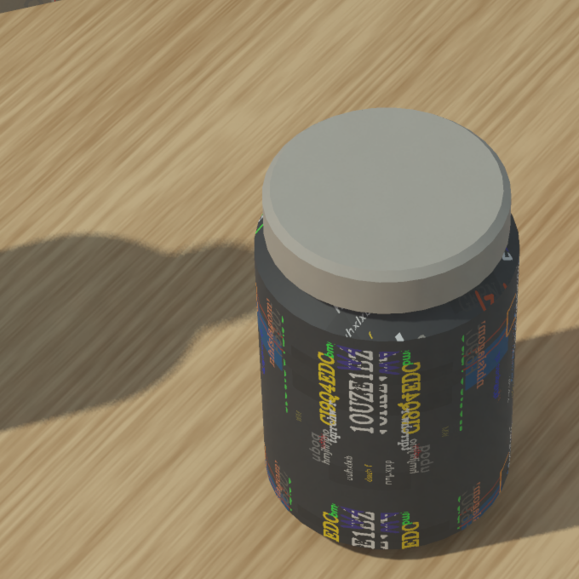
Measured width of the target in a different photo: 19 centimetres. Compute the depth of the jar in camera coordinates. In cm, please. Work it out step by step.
Real span ≈ 6.5 cm
Edges: (258, 328), (515, 328)
Apparent span = 515 - 258 = 257 px
Focal length ≈ 2730 px
Distance = focal length · real span / apparent span = 2730 · 6.5 / 257 = 69.0 cm
